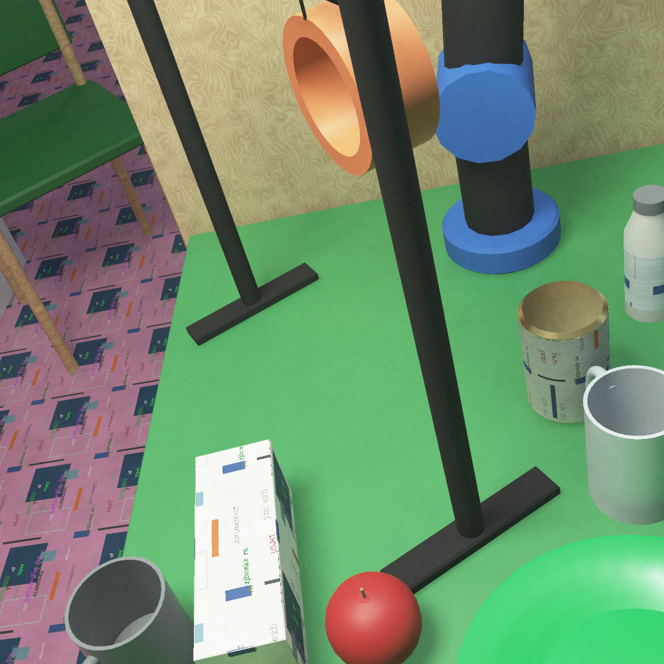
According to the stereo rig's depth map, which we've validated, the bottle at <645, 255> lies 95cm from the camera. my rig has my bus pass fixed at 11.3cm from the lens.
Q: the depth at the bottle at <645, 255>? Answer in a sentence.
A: I'll go with the given 95cm.
